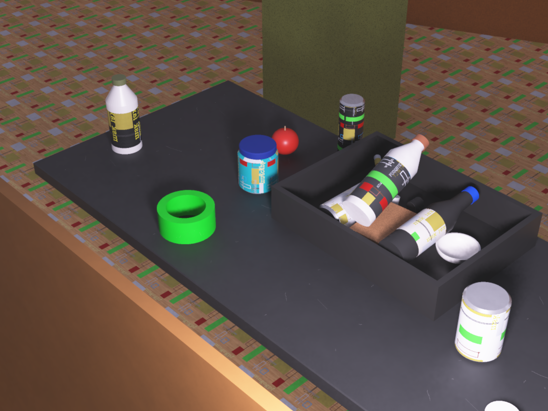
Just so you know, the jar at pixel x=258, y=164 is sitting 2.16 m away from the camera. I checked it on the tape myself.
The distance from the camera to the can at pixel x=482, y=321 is 1.66 m.
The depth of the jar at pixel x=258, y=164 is 2.16 m.
